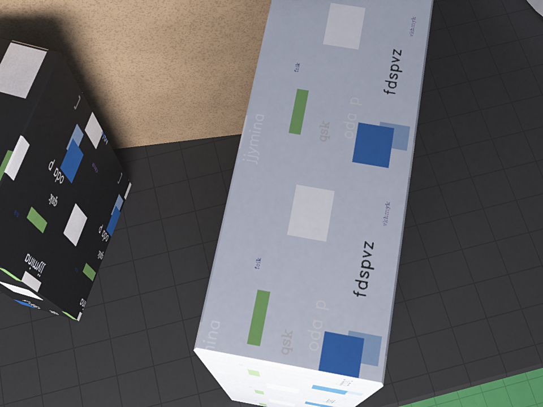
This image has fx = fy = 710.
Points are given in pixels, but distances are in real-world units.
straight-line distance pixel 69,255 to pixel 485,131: 0.29 metres
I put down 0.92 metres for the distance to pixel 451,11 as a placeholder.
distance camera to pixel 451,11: 0.53 metres
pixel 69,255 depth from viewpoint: 0.41 metres
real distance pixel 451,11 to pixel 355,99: 0.3 metres
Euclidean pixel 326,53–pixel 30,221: 0.17 metres
